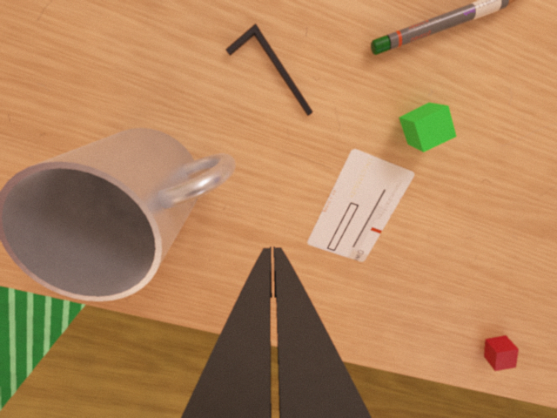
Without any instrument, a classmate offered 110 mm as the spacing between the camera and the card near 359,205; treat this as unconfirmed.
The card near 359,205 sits 239 mm from the camera.
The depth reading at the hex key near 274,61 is 192 mm.
